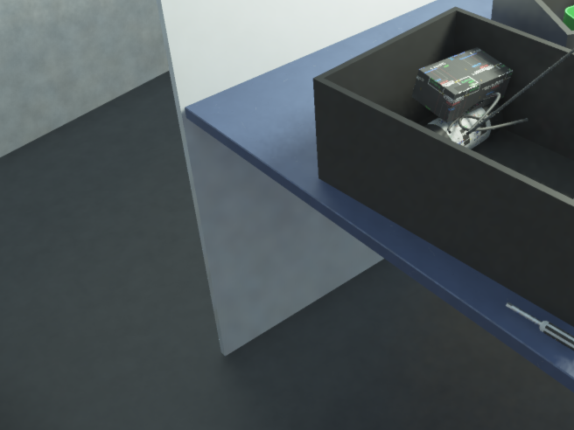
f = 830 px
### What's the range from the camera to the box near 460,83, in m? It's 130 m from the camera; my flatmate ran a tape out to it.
130 m can't be right. It looks like about 1.56 m.

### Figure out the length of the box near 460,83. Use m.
0.19 m

